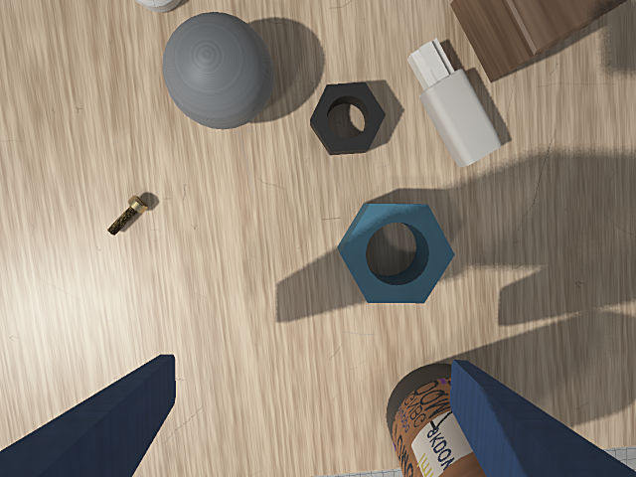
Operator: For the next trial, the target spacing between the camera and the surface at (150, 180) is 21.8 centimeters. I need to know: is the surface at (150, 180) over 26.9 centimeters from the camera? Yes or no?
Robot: no
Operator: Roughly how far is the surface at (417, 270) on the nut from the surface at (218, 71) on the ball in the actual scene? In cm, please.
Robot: ~10.4 centimeters
